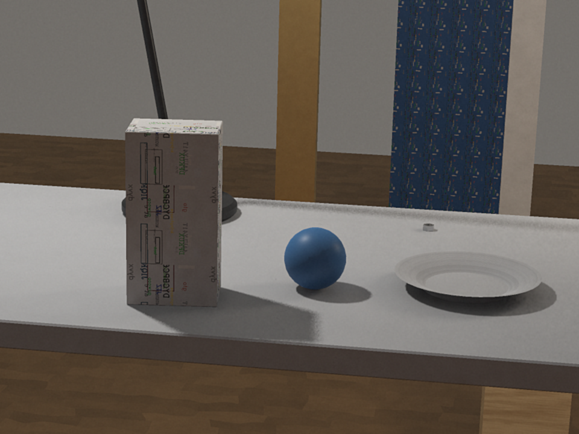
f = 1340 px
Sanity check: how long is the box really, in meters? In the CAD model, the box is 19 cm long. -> 0.19
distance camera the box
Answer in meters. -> 1.34
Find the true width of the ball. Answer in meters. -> 0.06
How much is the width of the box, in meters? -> 0.1
